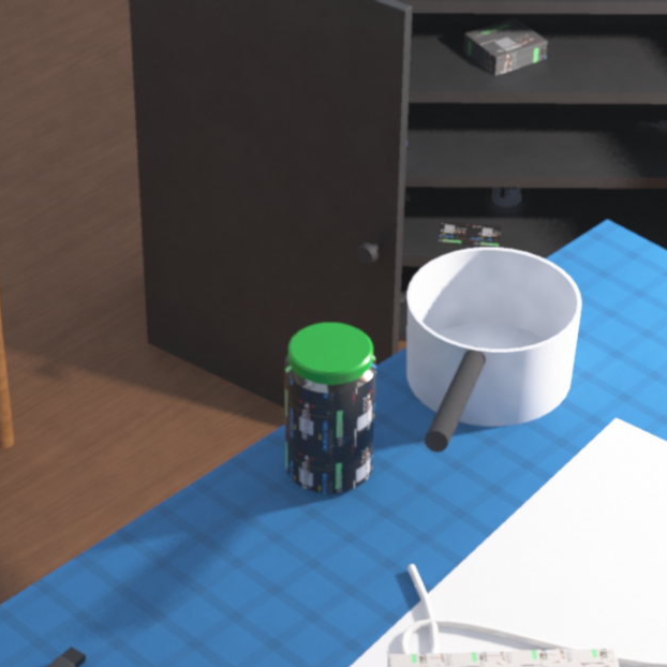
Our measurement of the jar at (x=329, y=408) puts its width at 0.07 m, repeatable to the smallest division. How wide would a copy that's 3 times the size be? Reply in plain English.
That comes to 0.21 m.
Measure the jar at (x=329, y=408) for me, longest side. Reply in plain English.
It's 0.14 m long.
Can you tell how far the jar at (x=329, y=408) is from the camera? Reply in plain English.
The camera is 1.74 m from the jar at (x=329, y=408).
